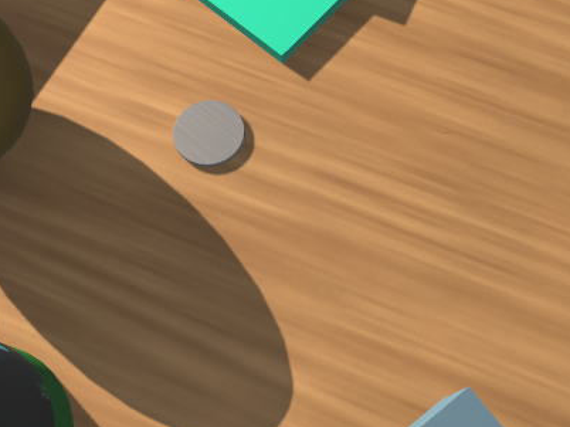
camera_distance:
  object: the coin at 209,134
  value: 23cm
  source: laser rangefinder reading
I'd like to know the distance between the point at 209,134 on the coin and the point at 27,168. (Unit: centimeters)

6.2 centimetres

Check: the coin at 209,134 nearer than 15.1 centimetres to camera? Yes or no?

no

